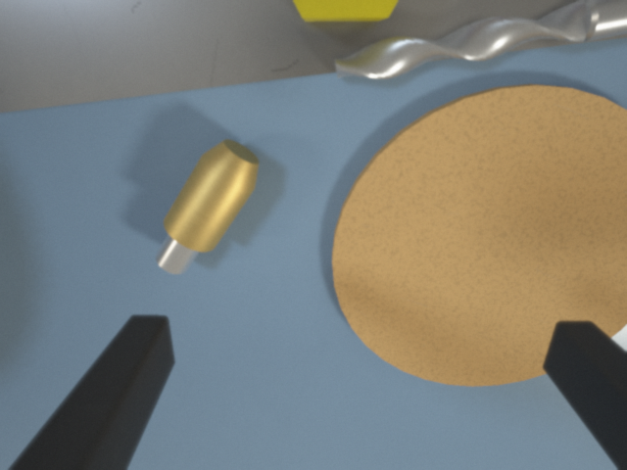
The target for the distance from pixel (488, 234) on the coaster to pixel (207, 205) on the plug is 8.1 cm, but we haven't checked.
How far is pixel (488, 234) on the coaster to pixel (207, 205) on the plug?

8.3 cm

